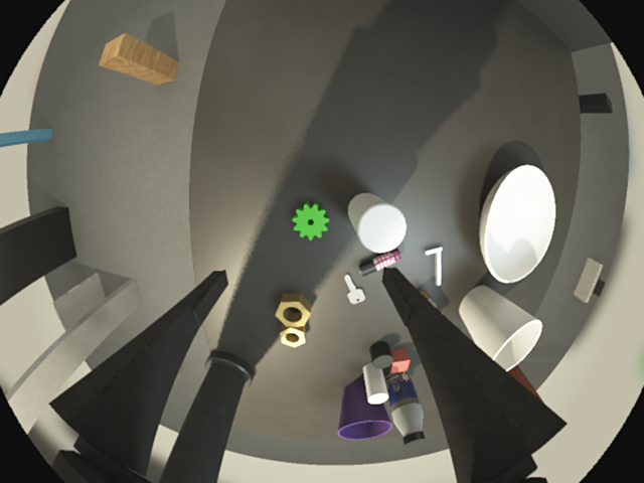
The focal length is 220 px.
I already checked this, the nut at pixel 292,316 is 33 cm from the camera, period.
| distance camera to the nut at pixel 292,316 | 33 cm |
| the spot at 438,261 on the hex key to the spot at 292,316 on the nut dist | 24.1 cm |
